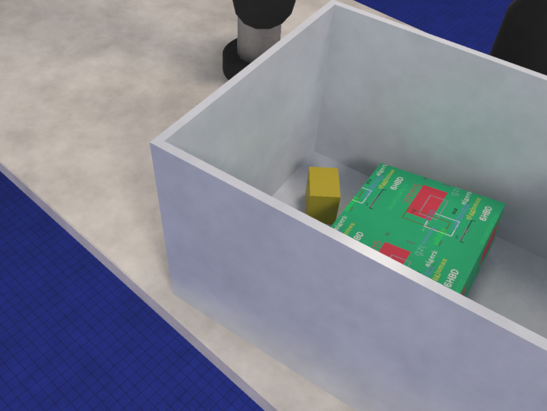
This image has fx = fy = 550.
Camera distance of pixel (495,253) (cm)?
66
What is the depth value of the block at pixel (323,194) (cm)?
64.3
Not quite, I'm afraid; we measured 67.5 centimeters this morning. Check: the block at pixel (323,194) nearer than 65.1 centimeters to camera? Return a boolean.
false
